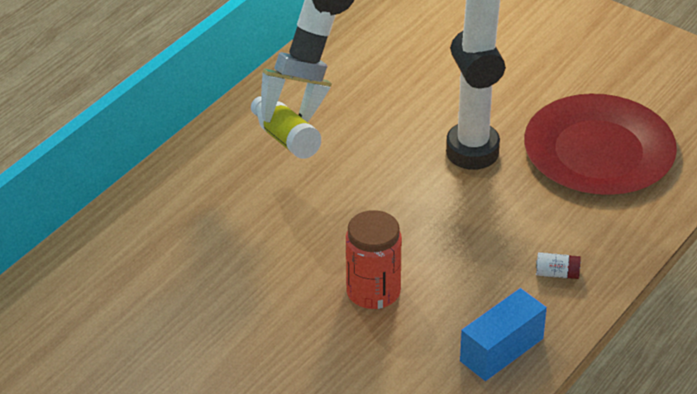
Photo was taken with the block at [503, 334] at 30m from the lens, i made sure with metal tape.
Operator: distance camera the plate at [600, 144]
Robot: 2.6m
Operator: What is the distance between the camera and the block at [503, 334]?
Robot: That 30m doesn't fit this picture. I'd estimate 2.24m.
